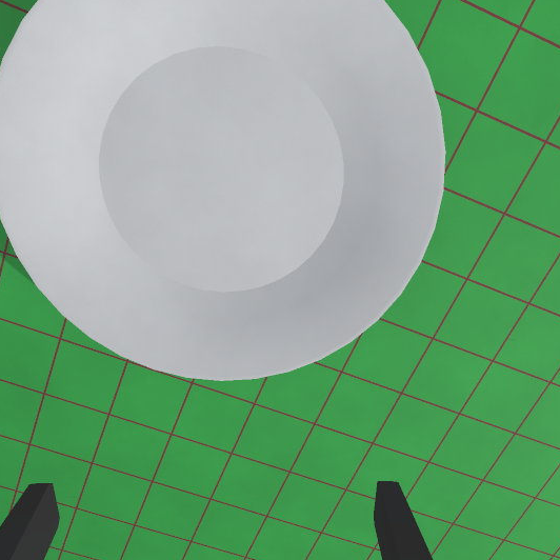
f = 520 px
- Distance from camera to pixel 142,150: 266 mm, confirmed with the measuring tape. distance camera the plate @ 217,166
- 270 mm.
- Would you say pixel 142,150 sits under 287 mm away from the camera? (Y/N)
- Y.
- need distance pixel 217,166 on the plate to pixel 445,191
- 124 mm.
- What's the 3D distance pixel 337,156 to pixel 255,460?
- 205 mm.
